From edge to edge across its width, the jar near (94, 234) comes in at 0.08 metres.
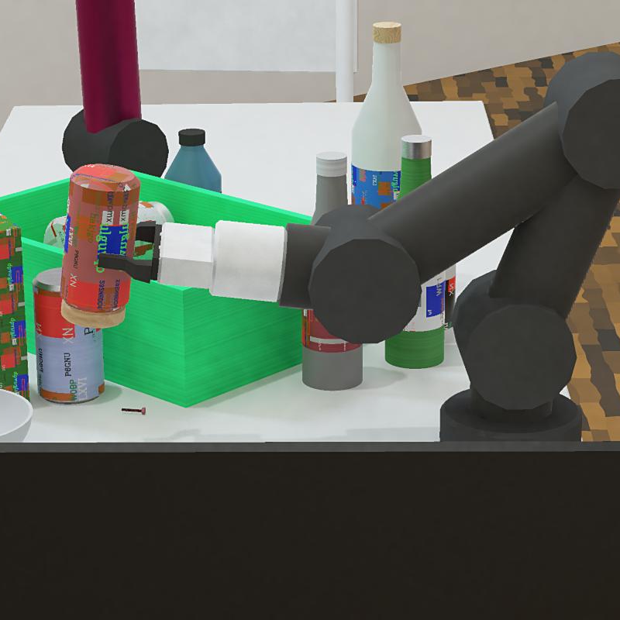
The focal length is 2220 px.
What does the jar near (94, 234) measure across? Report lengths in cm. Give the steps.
Physical span = 8.0 cm (as stated)
There's nothing to calculate: the width is 8.0 cm.
